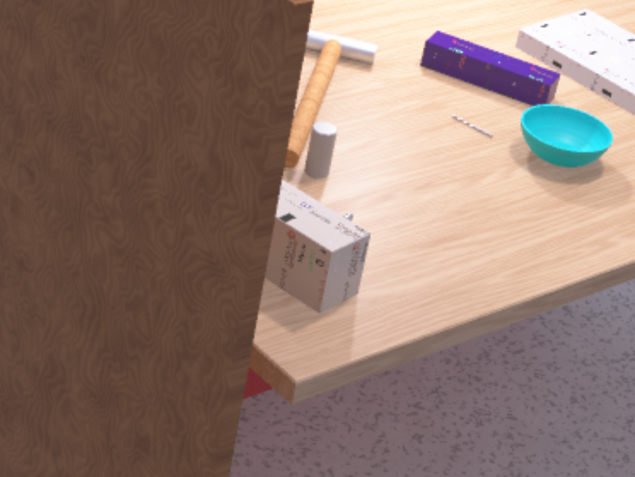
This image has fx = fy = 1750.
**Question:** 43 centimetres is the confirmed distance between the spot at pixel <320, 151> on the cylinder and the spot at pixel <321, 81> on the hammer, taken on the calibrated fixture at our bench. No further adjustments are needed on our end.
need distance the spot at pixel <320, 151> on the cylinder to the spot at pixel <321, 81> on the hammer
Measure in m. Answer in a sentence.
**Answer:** I get 0.43 meters.

